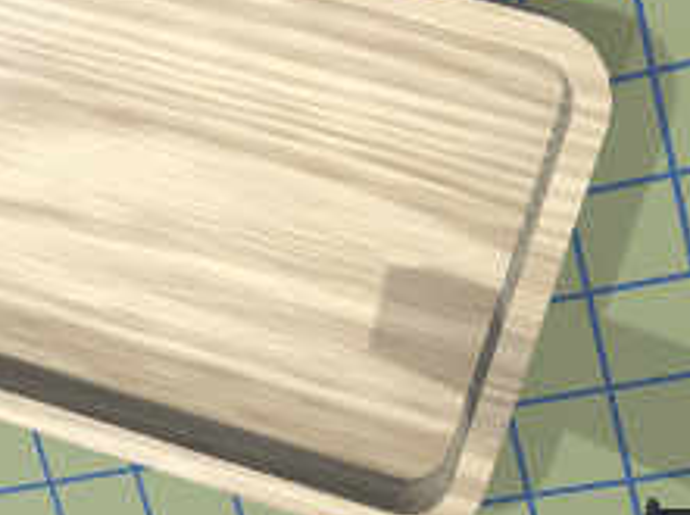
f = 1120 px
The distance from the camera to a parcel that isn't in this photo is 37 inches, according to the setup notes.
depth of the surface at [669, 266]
7.1 inches
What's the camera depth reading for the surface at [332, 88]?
6.8 inches
